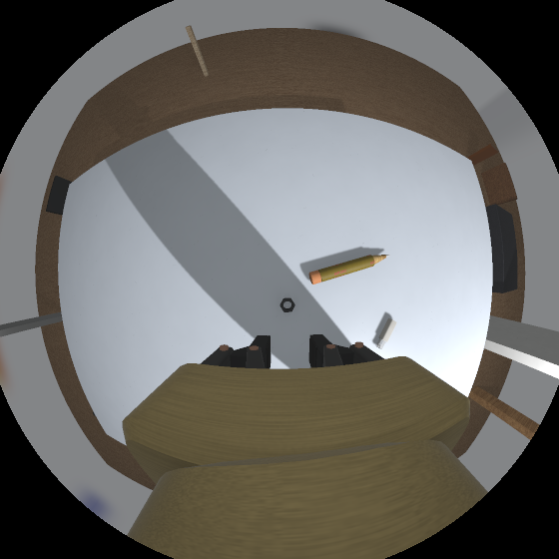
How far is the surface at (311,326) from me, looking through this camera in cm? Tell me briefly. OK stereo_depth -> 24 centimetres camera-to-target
From what you told me, 24 centimetres.
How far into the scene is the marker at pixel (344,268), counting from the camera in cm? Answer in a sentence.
It's 22.1 centimetres away.
